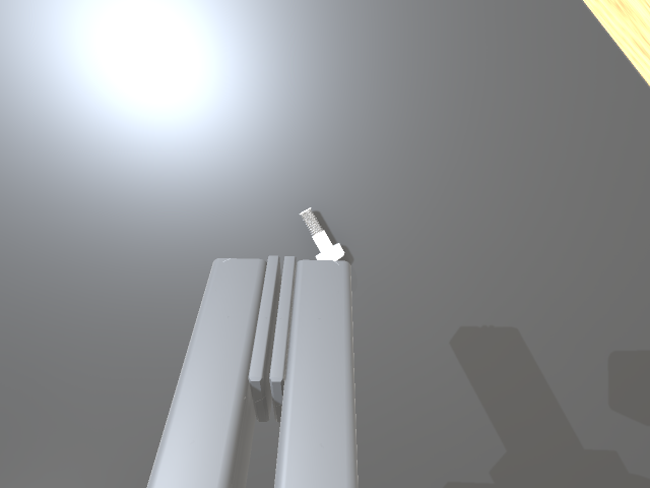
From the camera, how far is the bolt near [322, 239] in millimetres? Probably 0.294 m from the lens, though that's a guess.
241 mm.
